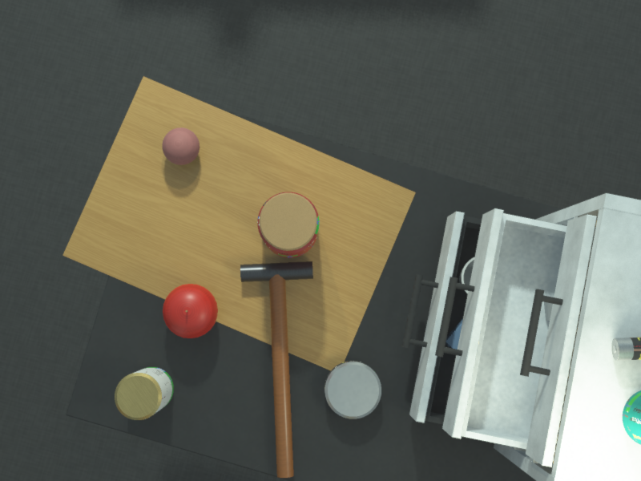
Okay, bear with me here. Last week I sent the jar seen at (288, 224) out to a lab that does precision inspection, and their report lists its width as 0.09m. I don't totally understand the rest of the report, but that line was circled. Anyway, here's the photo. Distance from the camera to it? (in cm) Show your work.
True size = 9.0 cm, as given
Opposite edges: (257, 224), (319, 224)
Apparent size = 319 - 257 = 62 px
Focal length ≈ 900 px
Distance = focal length * true size / apparent size = 900 * 9.0 / 62 = 130.6 cm
